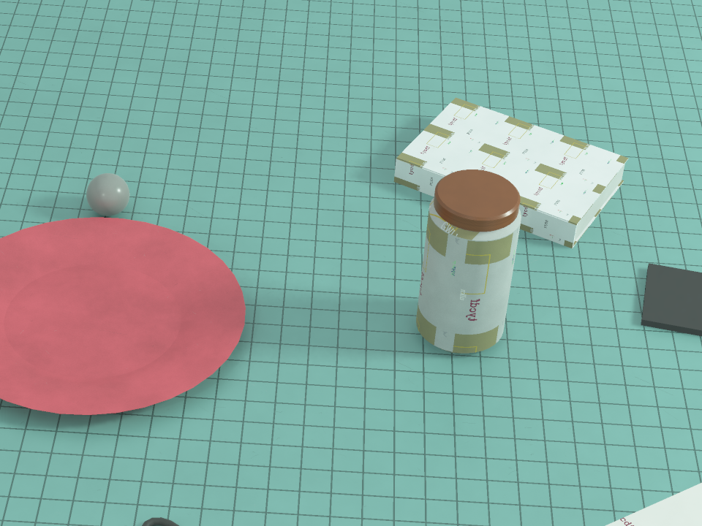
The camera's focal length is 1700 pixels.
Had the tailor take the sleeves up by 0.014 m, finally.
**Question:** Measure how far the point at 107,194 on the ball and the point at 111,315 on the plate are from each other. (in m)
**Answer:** 0.14 m

